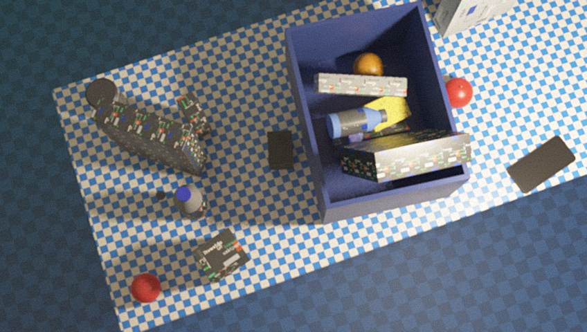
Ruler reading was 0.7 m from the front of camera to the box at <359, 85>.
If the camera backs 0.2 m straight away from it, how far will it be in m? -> 0.9
